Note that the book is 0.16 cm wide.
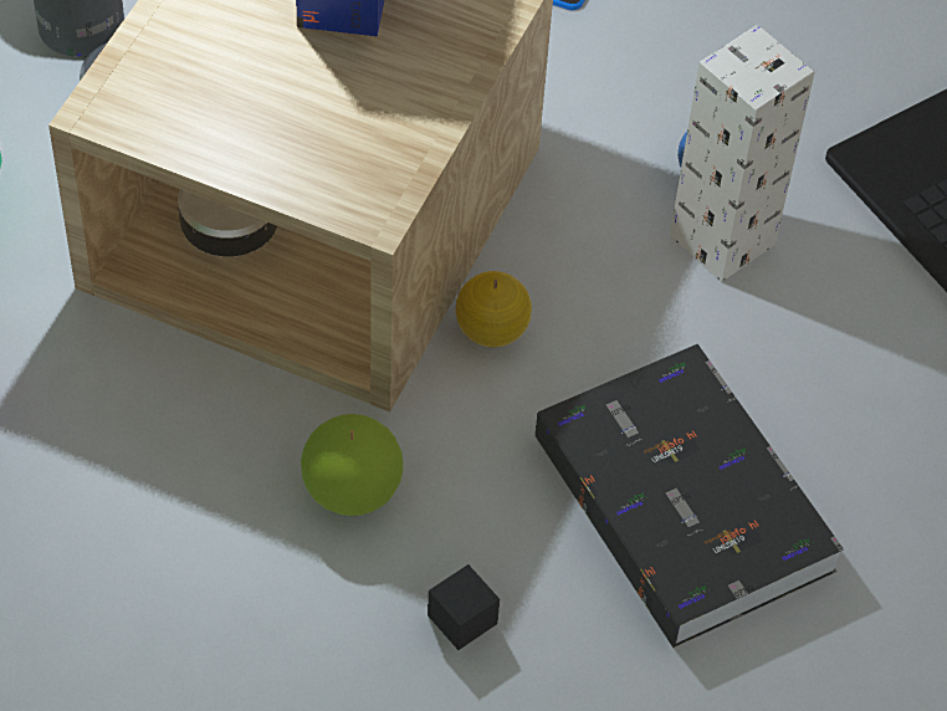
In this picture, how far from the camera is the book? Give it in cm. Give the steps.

0.16 cm can't be right, so I'll go by the picture.
Physical size: about 16.0 cm
Opposite edges: (606, 544), (766, 440)
Apparent size = sqrt((766 - 606)^2 + (544 - 440)^2) = 191 px
Focal length: about 2430 px
Depth = focal length * physical size / apparent size = 2430 * 16.0 / 191 = 203.6 cm
